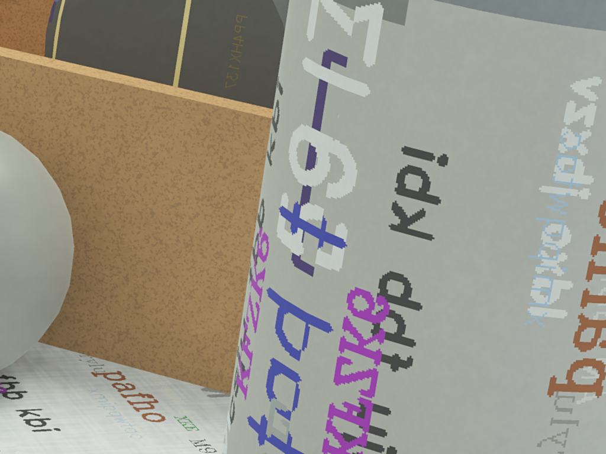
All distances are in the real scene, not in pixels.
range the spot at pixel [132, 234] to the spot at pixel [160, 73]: 6 cm
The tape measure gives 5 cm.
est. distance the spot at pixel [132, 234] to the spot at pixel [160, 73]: 5 cm
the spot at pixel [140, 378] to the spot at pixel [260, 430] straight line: 20 cm
